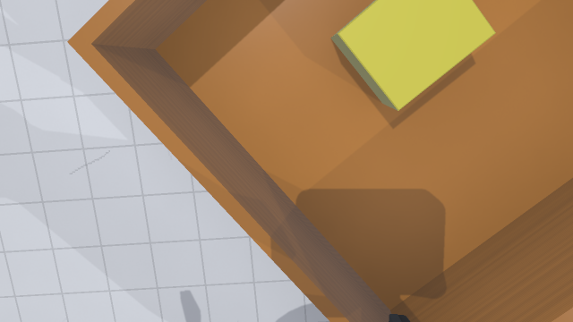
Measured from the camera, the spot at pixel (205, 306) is 0.194 meters away.
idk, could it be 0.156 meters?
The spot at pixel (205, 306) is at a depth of 0.194 meters.
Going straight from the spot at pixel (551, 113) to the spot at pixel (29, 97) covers 0.21 meters.
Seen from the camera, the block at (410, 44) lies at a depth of 0.138 meters.
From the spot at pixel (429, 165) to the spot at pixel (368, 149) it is 0.026 meters.
